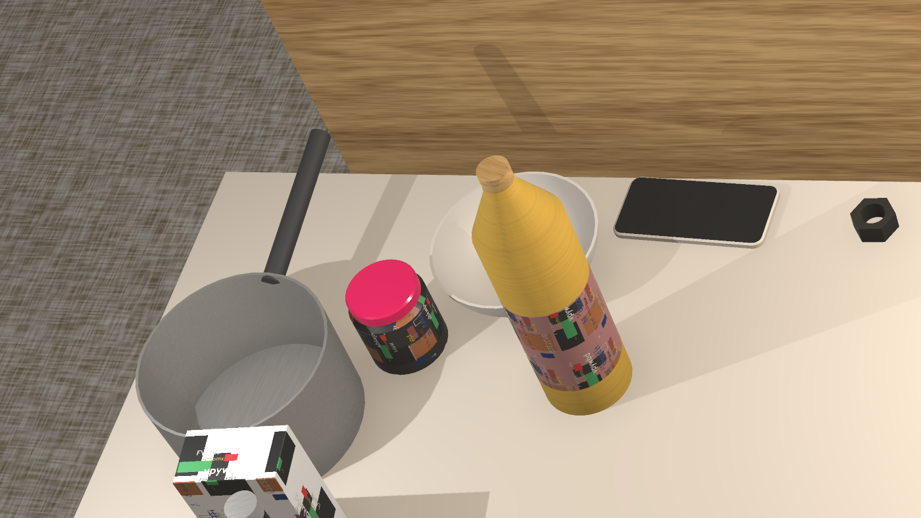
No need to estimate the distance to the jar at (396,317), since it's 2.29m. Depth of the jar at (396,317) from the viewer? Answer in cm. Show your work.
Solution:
Distance ≈ 229.0 cm, as given
So the depth is 229.0 cm.
